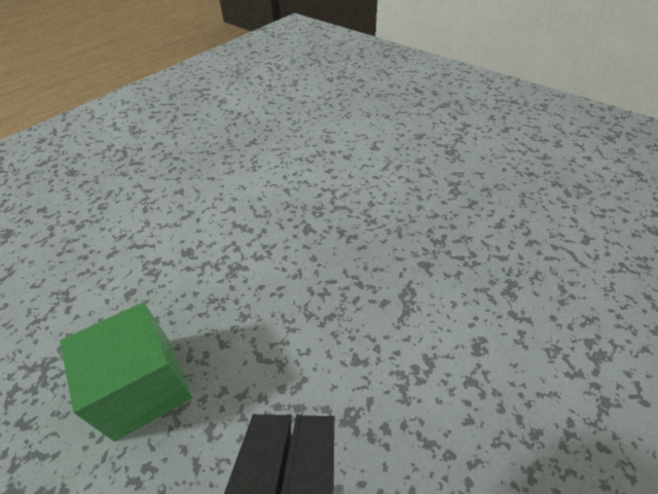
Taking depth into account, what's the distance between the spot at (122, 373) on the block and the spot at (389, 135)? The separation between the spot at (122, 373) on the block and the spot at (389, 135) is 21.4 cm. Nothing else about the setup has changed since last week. 21.4 cm
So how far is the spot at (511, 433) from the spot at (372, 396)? 5.1 cm
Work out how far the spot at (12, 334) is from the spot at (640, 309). 27.9 cm
